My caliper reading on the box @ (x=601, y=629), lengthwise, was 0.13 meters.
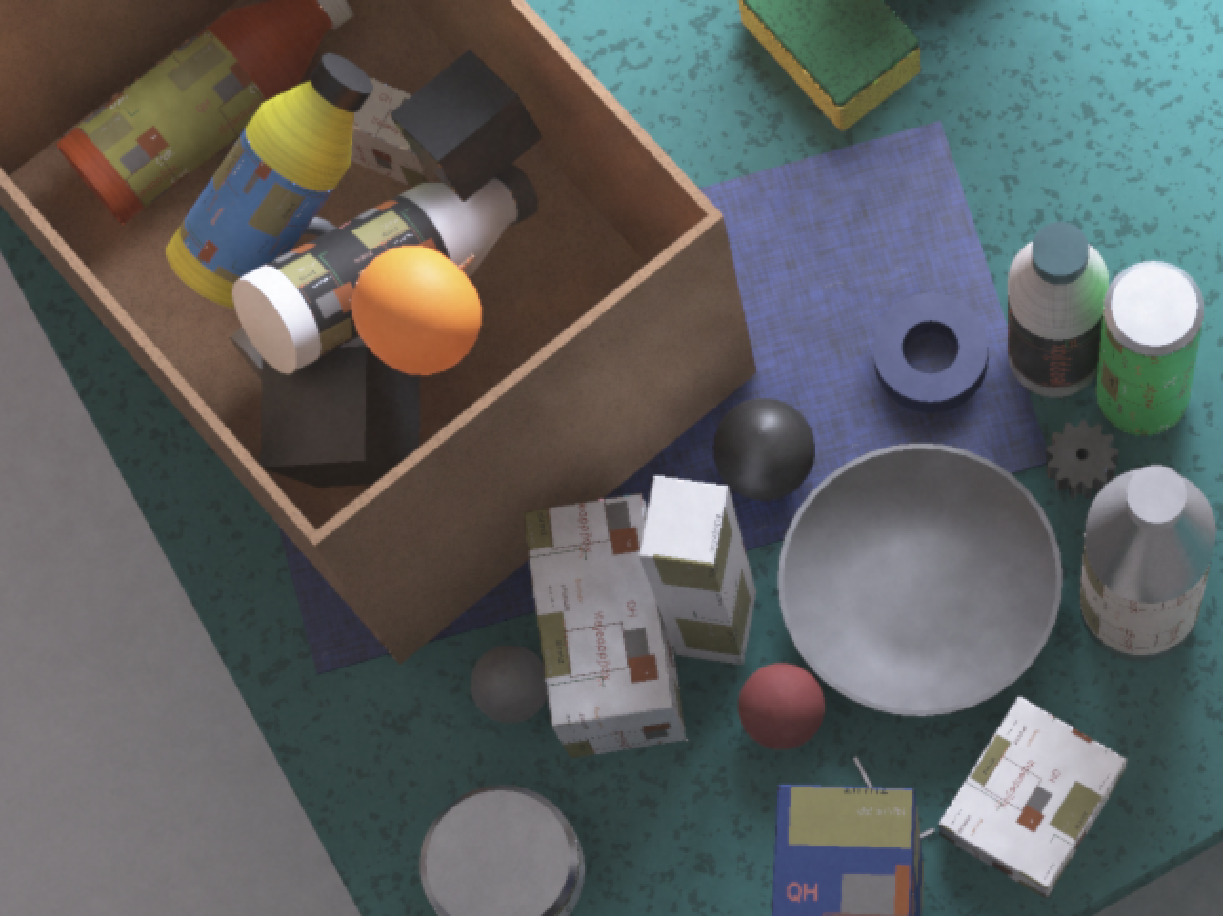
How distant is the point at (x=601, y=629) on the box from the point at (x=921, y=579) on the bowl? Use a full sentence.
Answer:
Going straight from the point at (x=921, y=579) on the bowl to the point at (x=601, y=629) on the box covers 0.18 meters.
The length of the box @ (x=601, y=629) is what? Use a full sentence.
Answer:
The true length of the box @ (x=601, y=629), not its pixel size, is 0.13 meters.
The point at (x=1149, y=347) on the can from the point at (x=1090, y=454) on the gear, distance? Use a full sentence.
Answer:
Going straight from the point at (x=1149, y=347) on the can to the point at (x=1090, y=454) on the gear covers 0.11 meters.
